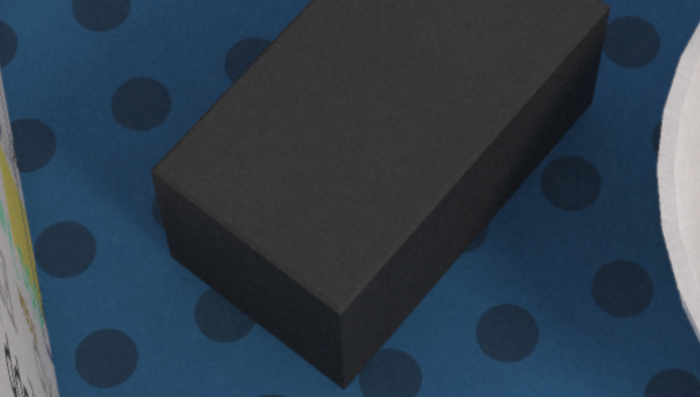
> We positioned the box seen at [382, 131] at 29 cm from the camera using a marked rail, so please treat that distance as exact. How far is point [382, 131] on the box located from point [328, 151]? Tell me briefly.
0.8 cm
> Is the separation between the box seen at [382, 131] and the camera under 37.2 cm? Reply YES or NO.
YES
